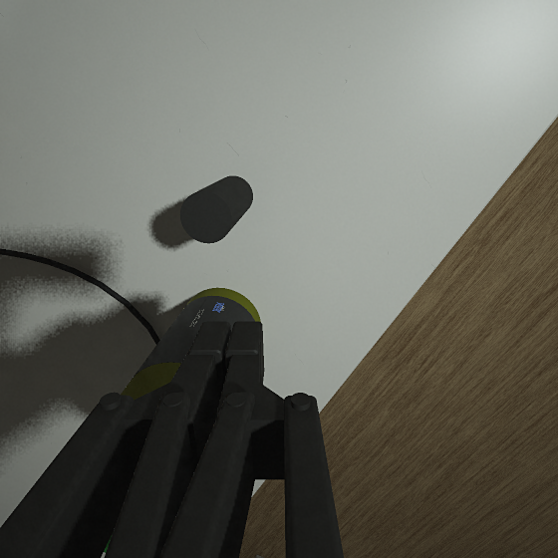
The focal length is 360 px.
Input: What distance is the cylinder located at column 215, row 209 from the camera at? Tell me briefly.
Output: Maybe 182 millimetres.
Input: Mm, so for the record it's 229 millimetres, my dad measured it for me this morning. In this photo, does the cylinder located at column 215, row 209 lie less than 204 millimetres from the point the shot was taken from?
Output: no
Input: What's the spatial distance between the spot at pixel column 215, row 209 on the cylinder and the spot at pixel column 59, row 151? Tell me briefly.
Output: Straight line: 184 millimetres.
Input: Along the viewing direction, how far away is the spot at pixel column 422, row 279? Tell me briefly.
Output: The depth is 327 millimetres.
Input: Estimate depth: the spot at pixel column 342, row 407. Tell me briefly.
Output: The depth is 1490 millimetres.
